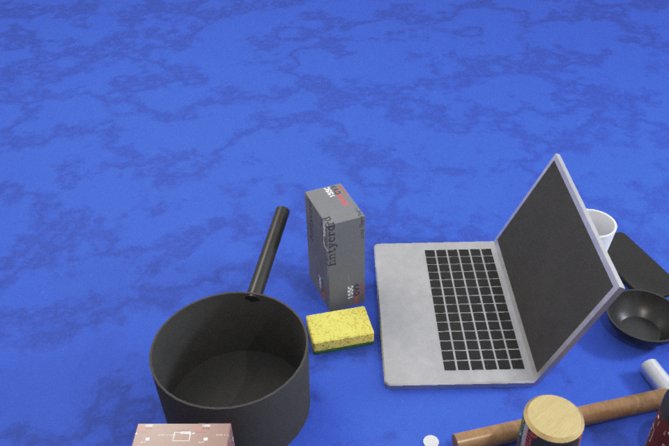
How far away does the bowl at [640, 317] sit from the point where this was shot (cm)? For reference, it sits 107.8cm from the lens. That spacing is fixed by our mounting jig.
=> 107.8
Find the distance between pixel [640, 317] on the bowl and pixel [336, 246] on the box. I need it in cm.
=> 47.4
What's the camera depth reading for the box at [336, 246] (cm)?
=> 103.5
